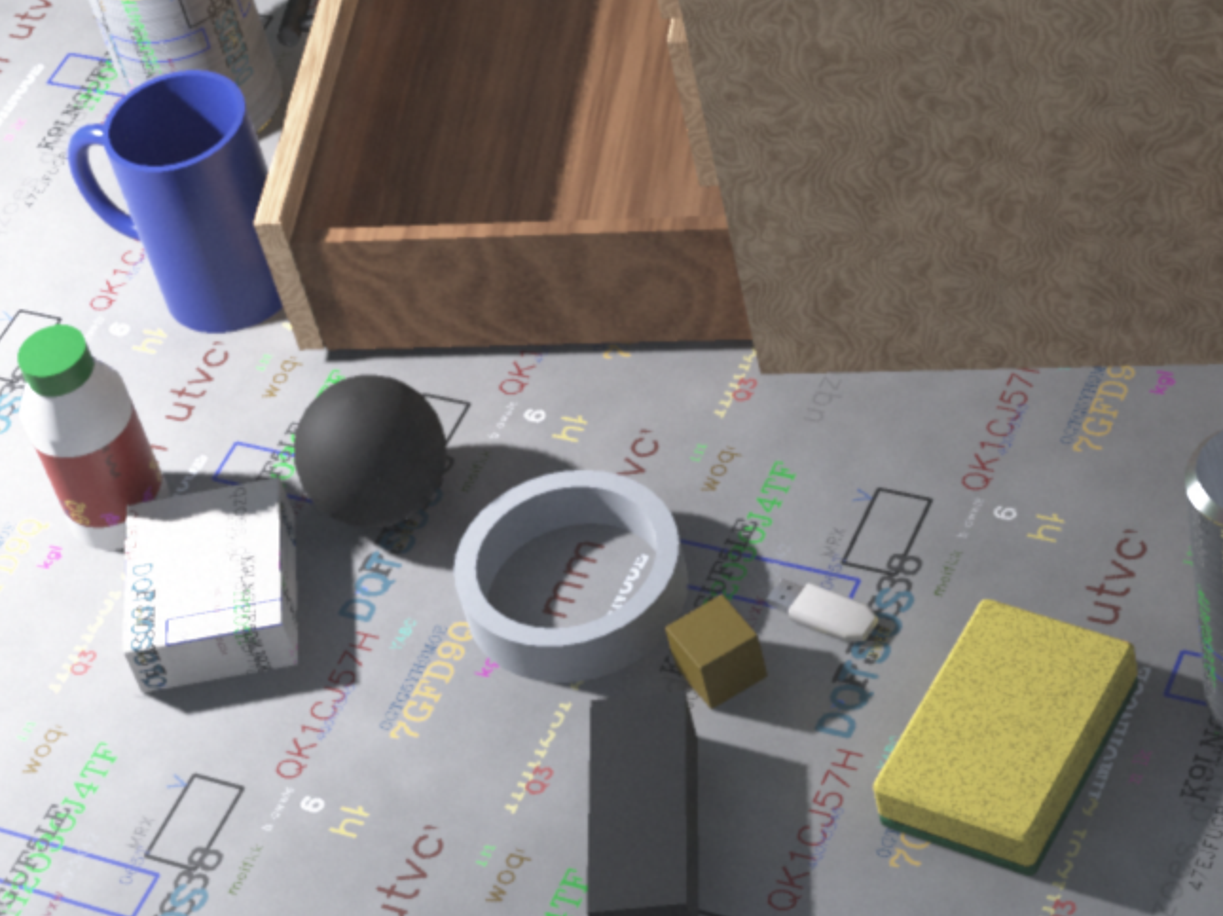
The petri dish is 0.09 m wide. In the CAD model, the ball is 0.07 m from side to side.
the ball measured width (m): 0.07
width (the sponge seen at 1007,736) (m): 0.08
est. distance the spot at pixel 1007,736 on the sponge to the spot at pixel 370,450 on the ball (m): 0.33
